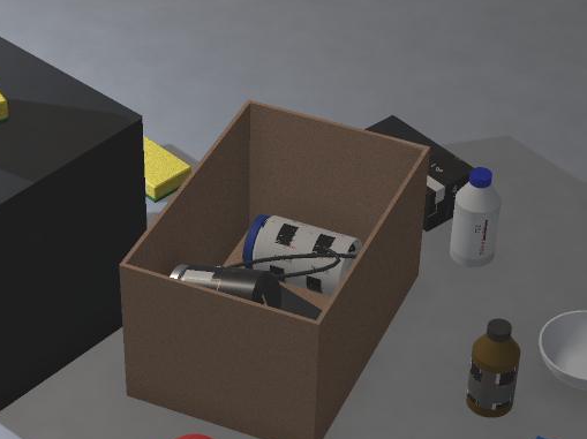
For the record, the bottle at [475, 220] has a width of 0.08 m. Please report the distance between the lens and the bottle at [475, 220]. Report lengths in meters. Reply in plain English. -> Depth: 3.1 m.
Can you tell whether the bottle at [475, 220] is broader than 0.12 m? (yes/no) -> no
